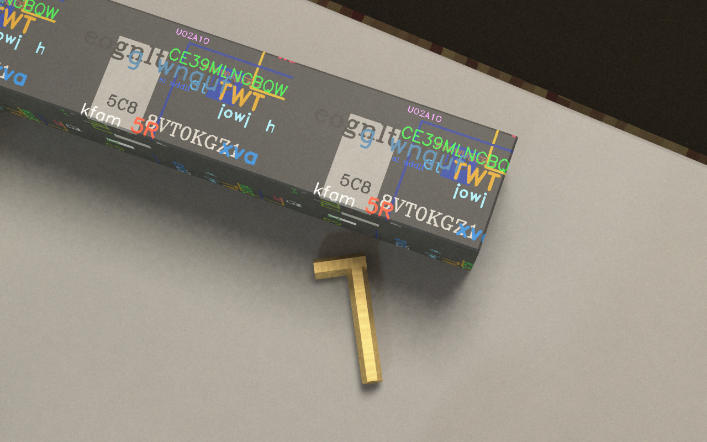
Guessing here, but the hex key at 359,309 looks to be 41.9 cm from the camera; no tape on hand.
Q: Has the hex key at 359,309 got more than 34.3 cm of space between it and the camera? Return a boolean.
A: true
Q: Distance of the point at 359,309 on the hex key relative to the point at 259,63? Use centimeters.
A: 9.5
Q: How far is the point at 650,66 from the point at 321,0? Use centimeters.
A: 36.4
